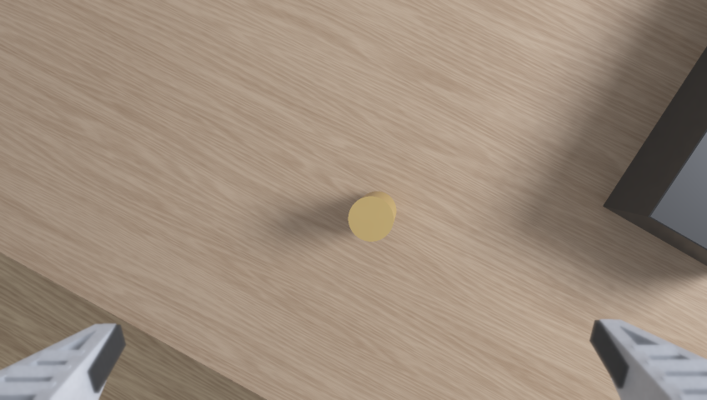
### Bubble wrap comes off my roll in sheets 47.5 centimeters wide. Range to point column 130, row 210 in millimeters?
480 mm

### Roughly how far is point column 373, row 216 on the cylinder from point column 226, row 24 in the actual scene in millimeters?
221 mm

